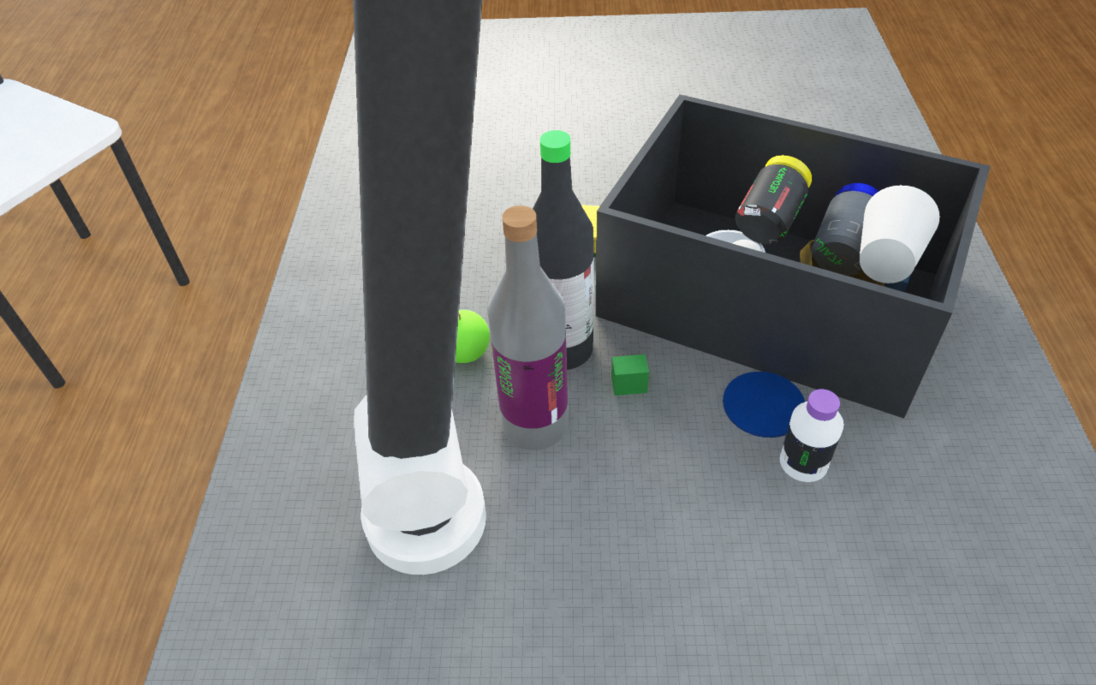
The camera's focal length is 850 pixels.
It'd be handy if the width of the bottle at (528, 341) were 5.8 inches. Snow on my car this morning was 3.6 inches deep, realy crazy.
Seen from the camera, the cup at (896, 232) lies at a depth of 34.6 inches.
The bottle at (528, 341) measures 2.9 inches across.
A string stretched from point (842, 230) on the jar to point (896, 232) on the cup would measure 3.8 inches.
